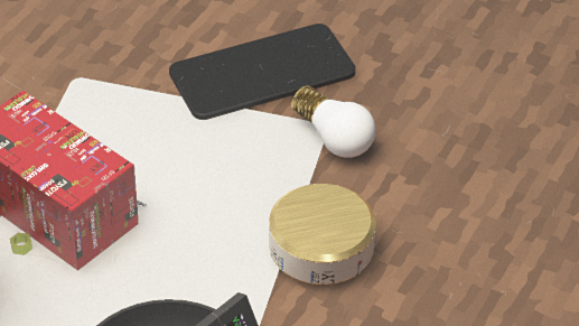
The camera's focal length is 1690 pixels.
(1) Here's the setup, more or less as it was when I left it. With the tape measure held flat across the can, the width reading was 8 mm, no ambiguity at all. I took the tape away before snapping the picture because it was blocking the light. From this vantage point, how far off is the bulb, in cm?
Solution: about 141cm
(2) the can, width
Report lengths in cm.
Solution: About 8cm, going by the photo. Is 8 mm a typo?
